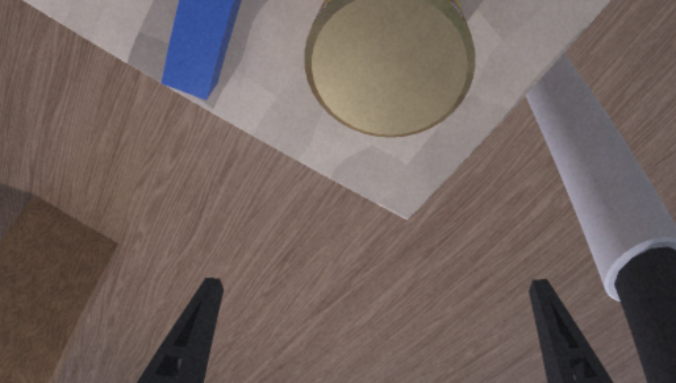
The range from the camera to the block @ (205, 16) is 0.284 m.
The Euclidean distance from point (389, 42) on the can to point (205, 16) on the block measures 0.143 m.
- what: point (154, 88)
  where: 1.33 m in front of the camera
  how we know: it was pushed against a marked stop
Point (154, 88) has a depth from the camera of 1.33 m.
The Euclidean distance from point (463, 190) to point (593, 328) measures 0.985 m.
